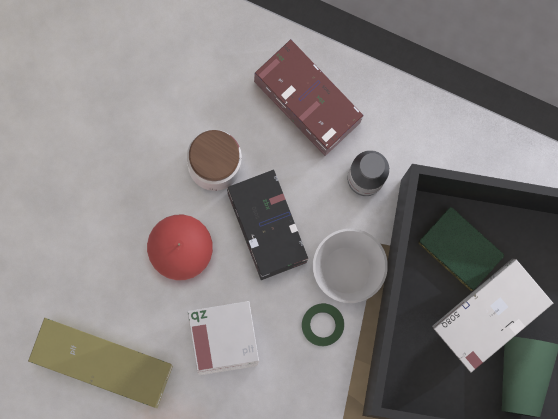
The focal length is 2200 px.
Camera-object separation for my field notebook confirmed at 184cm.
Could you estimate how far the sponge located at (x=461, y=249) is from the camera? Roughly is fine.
about 273cm

